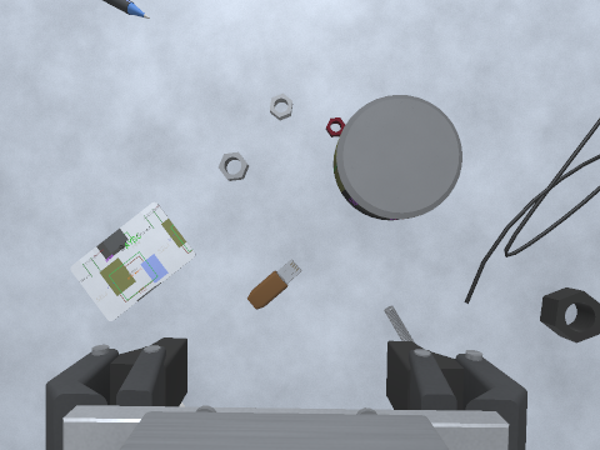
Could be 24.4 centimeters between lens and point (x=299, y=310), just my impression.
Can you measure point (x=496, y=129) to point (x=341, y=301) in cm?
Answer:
17.6
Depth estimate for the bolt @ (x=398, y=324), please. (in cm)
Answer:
26.8
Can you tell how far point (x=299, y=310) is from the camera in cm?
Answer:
27.8
